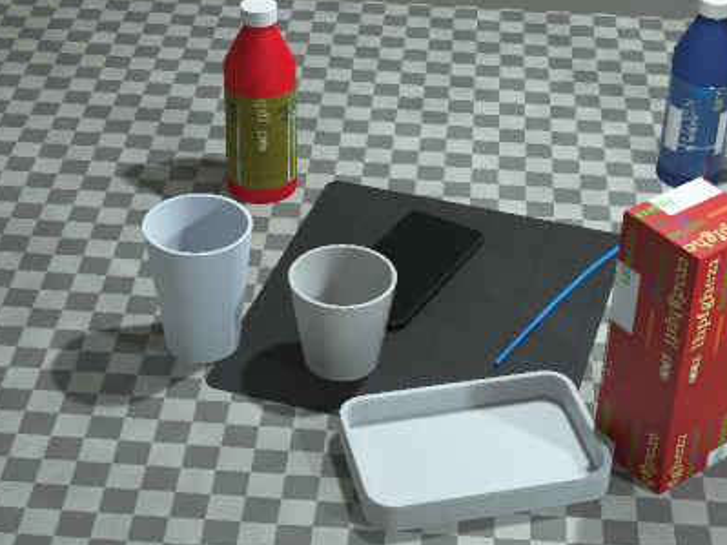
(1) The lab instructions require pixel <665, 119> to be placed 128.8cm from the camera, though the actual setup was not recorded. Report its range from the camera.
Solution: 142.5cm
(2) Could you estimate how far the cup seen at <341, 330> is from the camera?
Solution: 117.8cm
